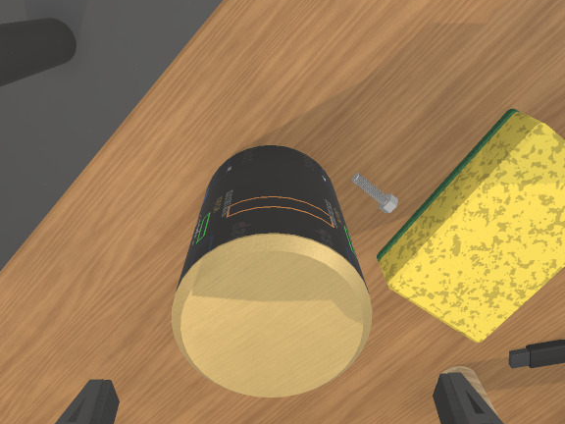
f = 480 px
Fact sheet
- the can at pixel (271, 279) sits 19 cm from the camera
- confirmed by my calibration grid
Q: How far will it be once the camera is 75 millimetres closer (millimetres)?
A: 115 millimetres
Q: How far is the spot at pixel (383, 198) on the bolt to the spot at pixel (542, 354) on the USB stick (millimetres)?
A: 191 millimetres
